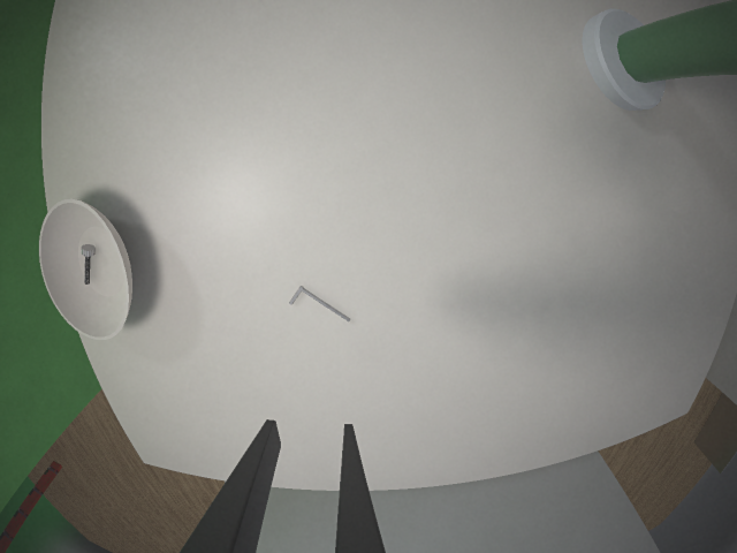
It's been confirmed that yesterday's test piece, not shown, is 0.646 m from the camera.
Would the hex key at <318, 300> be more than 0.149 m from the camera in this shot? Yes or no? Yes.
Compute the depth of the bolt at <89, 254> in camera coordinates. About 0.206 m.
